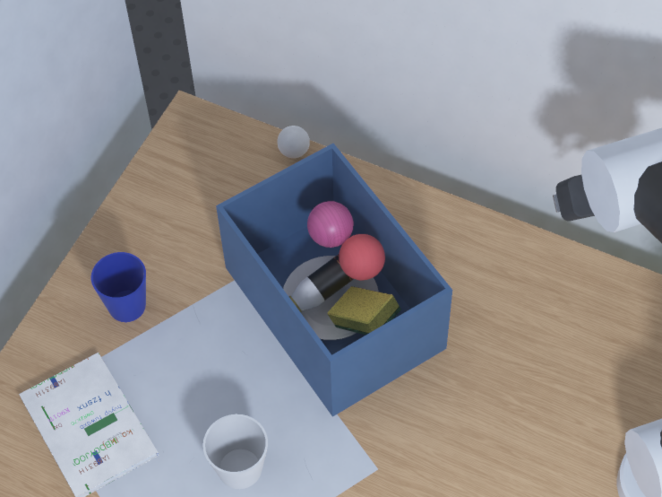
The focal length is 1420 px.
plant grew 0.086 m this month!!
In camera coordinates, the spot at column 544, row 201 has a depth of 2.2 m.
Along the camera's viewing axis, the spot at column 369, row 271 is 2 m out.
